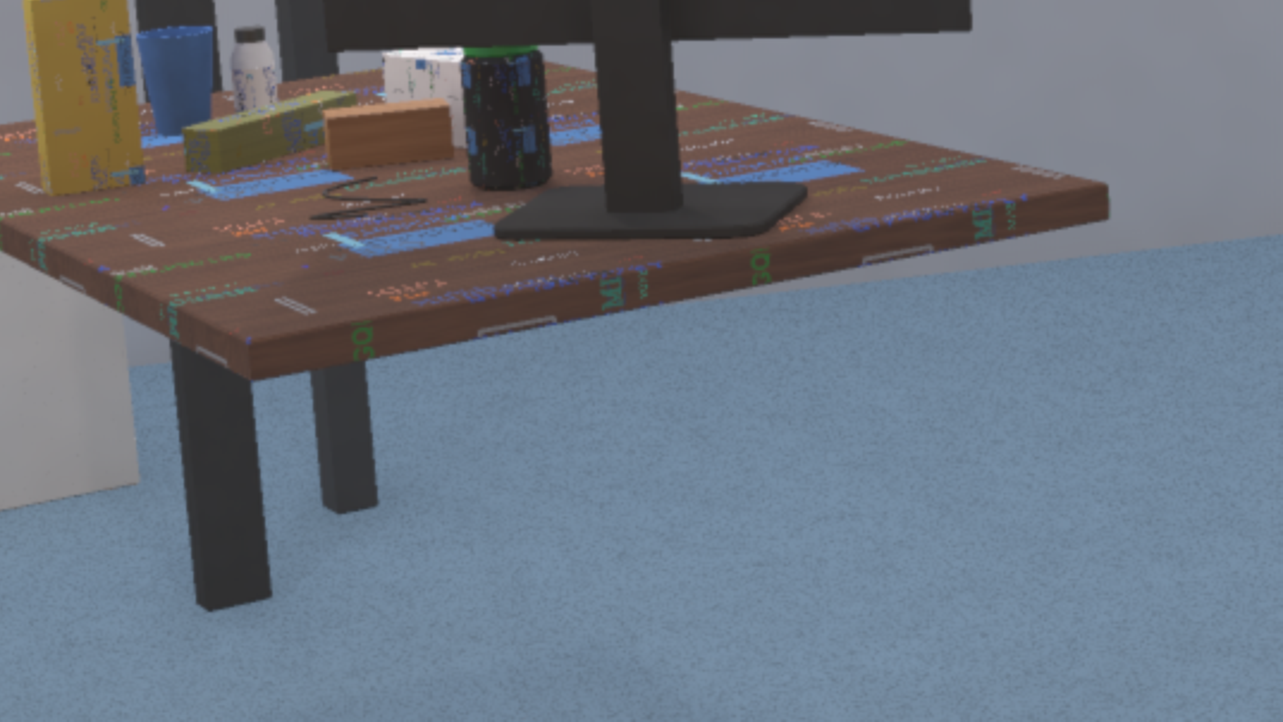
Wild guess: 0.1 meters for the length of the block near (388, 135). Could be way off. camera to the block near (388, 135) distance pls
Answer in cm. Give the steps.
True size ≈ 11.2 cm
Edge pixels: (325, 140), (451, 127)
Size in pixels = √((451 − 325)² + (140 − 127)²) = 127 px
Focal length ≈ 3180 px
Distance = focal length × true size / size in pixels = 3180 × 11.2 / 127 = 280.4 cm
